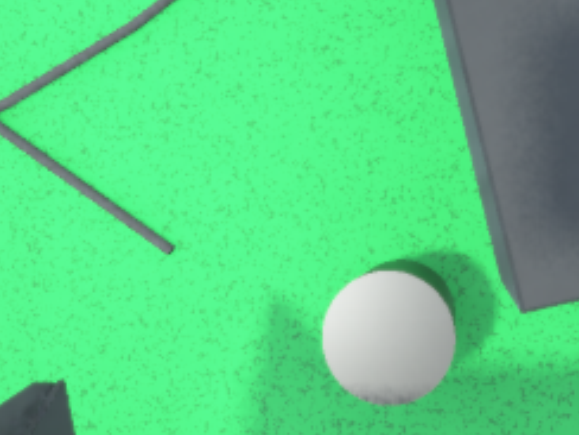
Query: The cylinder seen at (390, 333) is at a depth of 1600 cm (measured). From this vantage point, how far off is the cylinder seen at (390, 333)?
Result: It looks closer to 17.1 cm, so I'd double-check that 1600 cm.
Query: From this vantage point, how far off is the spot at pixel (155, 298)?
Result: Approx. 22.4 cm.
